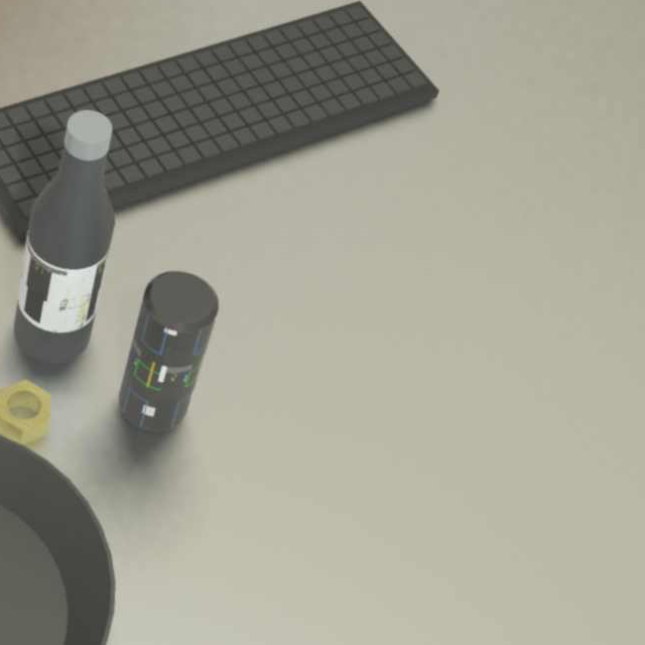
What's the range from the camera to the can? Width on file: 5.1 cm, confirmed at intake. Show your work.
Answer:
True span ≈ 5.1 cm, as given
Opposite edges: (132, 342), (203, 360)
Apparent span = sqrt((203 - 132)^2 + (360 - 342)^2) = 73 px
Focal length ≈ 1590 px
Depth = focal length * true span / apparent span = 1590 * 5.1 / 73 = 111.1 cm
